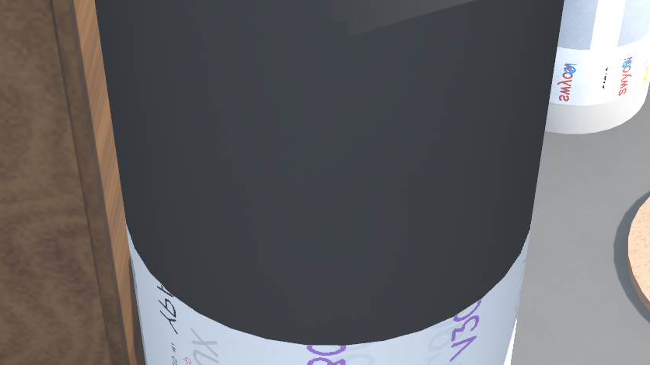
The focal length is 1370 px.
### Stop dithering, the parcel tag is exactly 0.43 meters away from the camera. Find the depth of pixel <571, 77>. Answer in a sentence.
That's 0.524 meters.

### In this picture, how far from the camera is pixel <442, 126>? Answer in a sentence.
I'd say 0.231 meters.

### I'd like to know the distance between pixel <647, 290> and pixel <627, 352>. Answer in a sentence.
It's about 0.027 meters.

